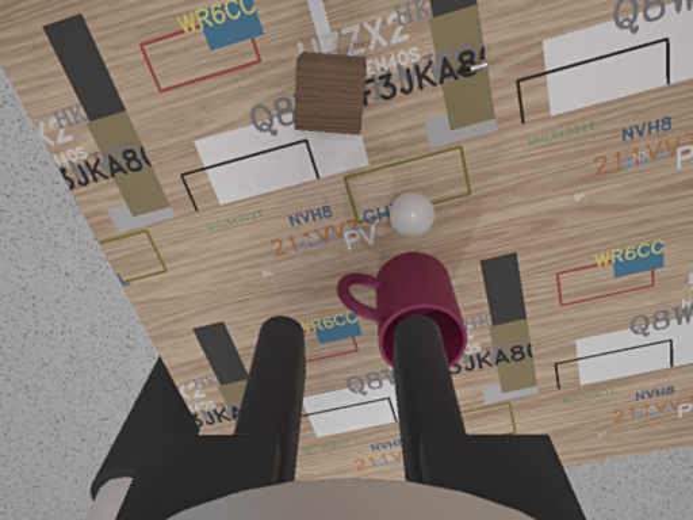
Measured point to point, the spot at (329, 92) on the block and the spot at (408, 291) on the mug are 15.4 centimeters apart.
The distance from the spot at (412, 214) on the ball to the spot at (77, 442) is 142.6 centimeters.
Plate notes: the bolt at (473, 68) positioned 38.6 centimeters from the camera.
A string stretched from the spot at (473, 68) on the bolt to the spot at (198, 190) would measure 23.2 centimeters.
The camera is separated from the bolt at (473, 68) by 38.6 centimeters.
